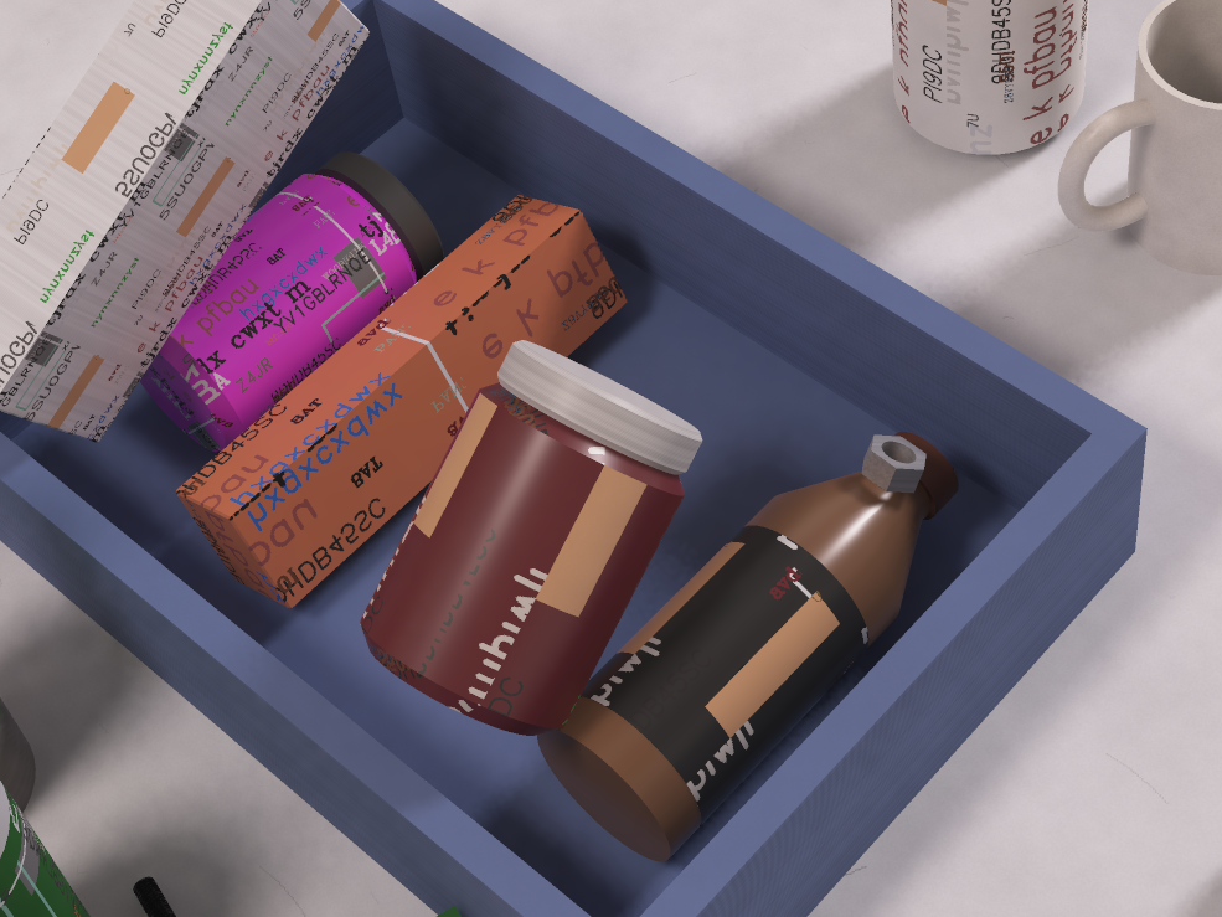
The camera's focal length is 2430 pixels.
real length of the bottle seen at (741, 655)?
Roughly 17.3 centimeters
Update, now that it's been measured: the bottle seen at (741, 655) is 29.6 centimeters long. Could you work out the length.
29.6 centimeters
